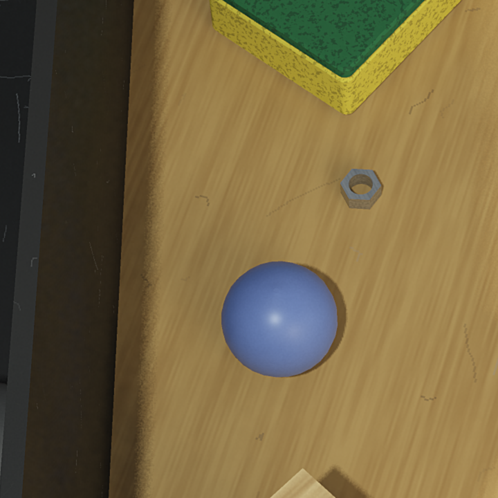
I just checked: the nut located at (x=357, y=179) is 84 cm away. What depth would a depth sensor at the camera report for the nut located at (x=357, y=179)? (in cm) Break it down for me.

Distance from the camera = 84.0 cm, as given
Answer: 84.0 cm
